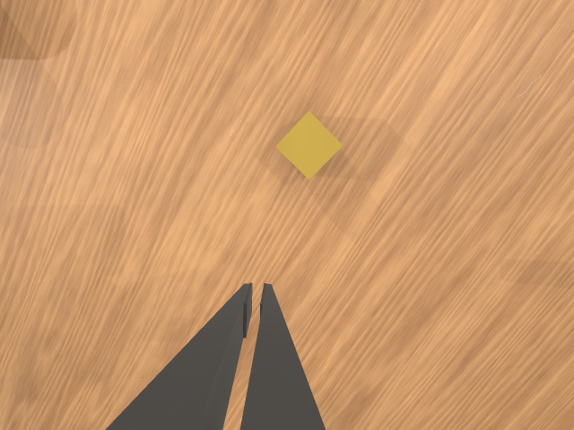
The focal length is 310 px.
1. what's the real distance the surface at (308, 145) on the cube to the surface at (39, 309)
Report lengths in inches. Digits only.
10
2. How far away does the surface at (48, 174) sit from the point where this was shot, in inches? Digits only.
9.1
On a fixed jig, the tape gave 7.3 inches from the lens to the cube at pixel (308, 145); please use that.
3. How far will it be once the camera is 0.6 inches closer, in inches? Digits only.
6.7
